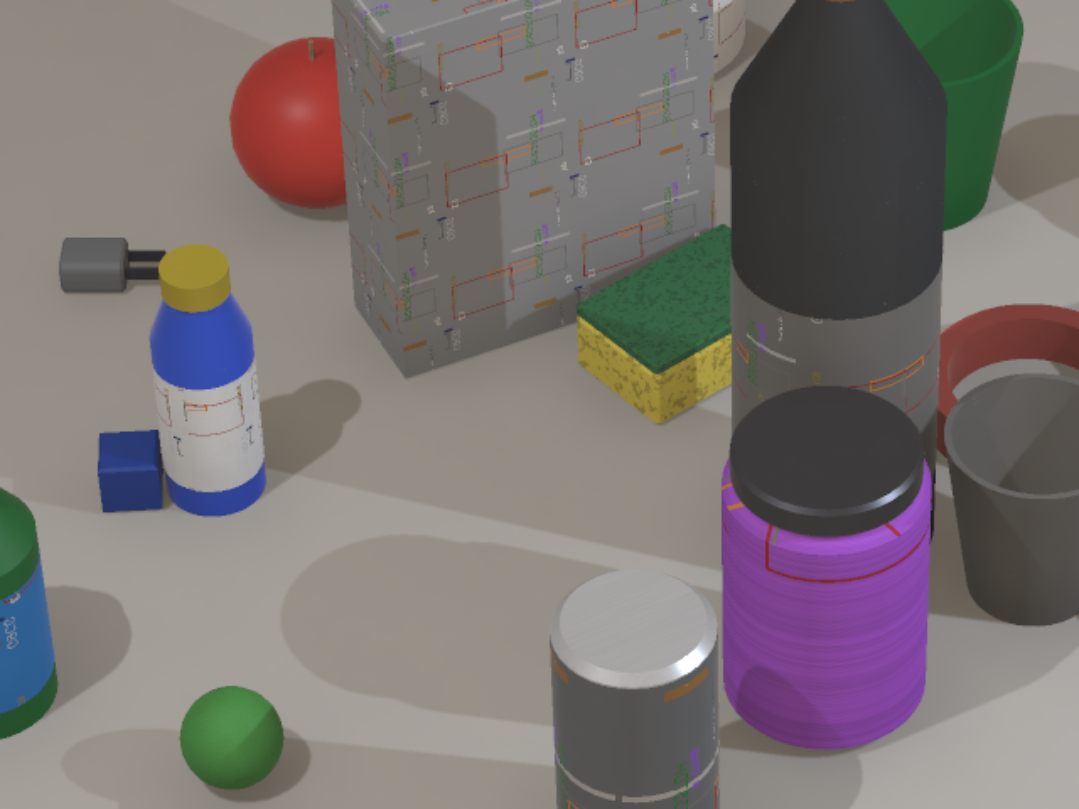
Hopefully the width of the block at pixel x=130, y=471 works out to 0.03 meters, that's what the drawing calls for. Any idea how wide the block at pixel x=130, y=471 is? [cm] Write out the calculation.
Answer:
Distance ~ 206.2 cm
Edge pixels: (98, 472), (162, 469)
Apparent span = sqrt((162 - 98)**2 + (472 - 469)**2) = 64 px
Focal length ~ 4700 px
Physical span = distance * apparent span / focal length = 206.2 * 64 / 4700 = 2.8 cm
